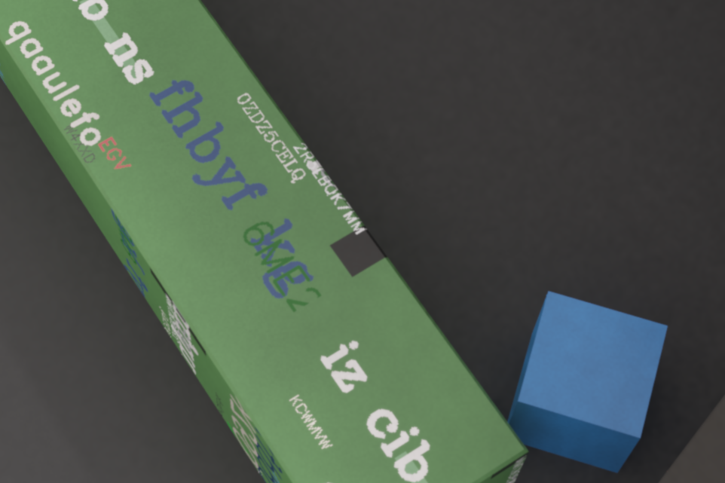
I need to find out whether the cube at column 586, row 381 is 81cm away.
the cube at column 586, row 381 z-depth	38.8cm
